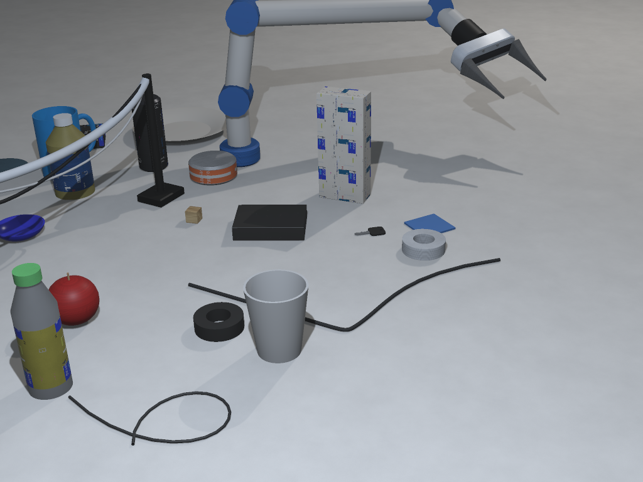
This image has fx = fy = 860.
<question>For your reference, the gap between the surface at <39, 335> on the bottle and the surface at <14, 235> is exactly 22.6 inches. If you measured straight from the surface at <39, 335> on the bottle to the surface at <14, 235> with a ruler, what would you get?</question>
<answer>22.6 inches</answer>
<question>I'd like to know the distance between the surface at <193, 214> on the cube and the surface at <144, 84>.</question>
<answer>11.1 inches</answer>
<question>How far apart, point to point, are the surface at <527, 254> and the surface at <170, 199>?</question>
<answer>29.8 inches</answer>
